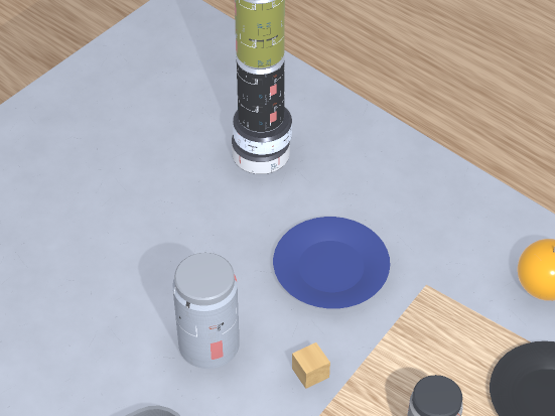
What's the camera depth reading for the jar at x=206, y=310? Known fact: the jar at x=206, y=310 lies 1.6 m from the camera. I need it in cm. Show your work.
Distance from the camera ≈ 160.0 cm (given)
There's nothing to calculate: the depth is 160.0 cm.
